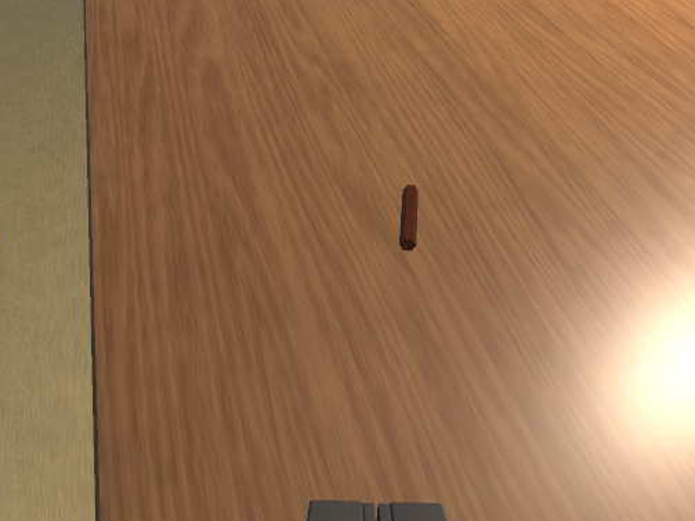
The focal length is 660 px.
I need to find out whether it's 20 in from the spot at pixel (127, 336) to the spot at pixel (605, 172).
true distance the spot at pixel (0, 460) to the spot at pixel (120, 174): 38 in
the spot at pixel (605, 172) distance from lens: 17 in
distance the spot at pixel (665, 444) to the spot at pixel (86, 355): 49 in
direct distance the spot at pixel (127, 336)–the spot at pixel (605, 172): 12 in
